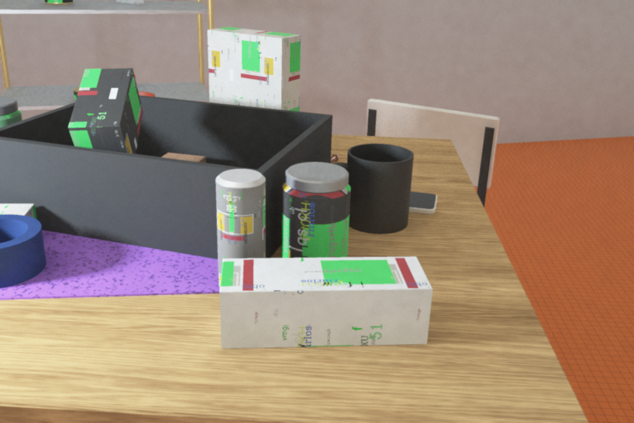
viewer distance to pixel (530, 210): 3.61 m.
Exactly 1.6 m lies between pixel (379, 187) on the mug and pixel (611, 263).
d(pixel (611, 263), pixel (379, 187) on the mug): 1.6 m.
